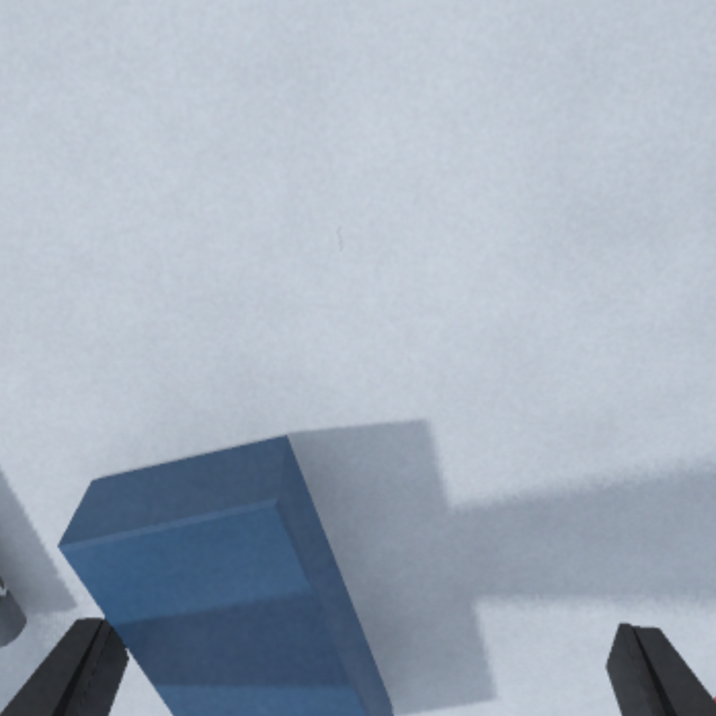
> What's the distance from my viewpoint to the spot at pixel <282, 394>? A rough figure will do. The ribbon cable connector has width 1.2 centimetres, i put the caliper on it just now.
11 centimetres.
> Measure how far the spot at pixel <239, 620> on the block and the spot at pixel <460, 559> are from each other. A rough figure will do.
4 centimetres.
